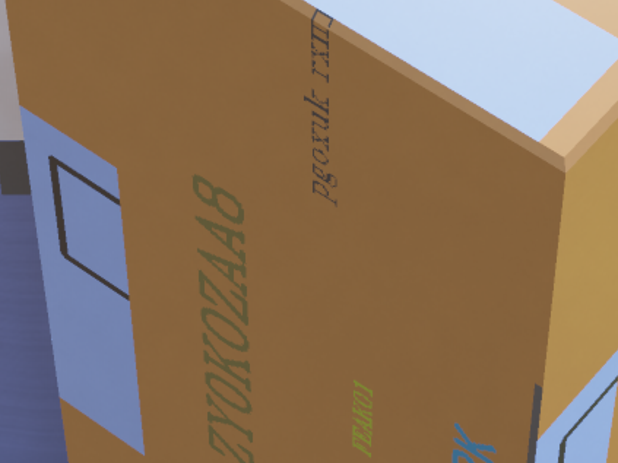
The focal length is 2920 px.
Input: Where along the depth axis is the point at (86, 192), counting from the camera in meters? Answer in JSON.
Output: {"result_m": 0.314}
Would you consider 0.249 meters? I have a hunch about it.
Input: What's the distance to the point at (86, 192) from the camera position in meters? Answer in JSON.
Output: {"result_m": 0.314}
